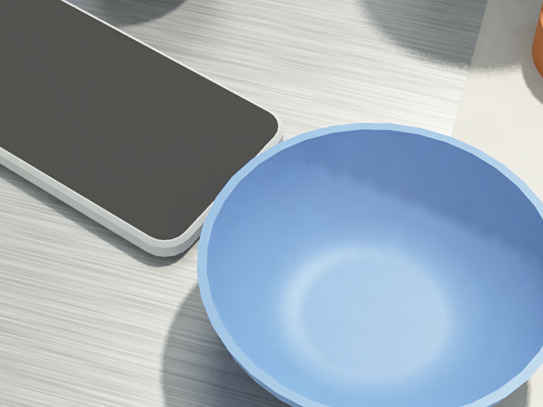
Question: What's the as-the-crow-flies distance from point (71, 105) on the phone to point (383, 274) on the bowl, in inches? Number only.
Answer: 5.1

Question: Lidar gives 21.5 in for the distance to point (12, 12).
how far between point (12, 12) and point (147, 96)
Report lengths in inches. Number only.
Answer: 2.7

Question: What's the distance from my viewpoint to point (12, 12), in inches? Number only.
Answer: 21.5

